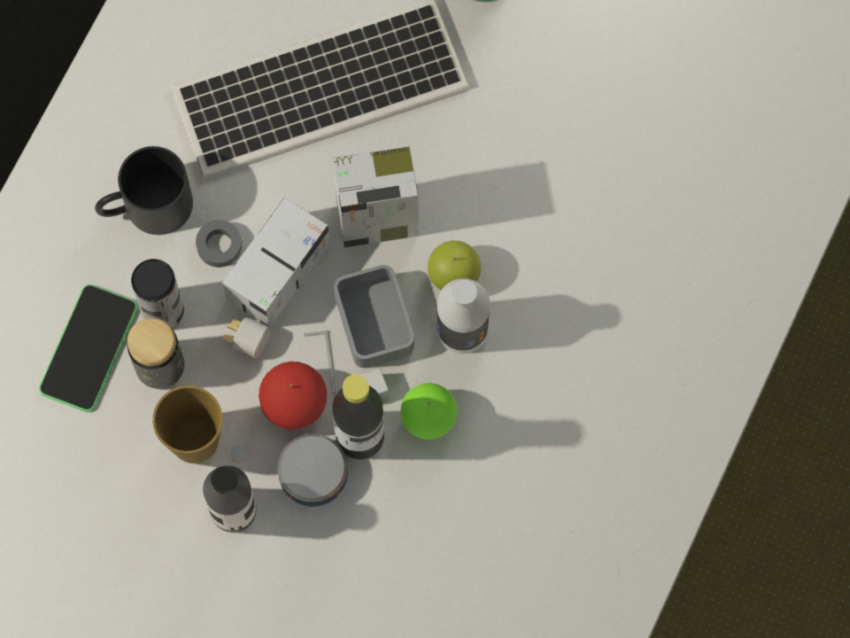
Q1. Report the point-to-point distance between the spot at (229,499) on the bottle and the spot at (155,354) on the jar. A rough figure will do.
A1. ~0.2 m

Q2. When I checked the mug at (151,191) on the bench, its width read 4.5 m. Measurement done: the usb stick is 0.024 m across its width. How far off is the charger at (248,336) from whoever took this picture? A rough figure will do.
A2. ~3.3 m

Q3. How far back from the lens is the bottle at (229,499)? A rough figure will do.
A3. ~3.1 m

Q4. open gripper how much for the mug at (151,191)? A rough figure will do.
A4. Roughly 0.1 m. The 4.5 m figure must have the wrong number or unit.

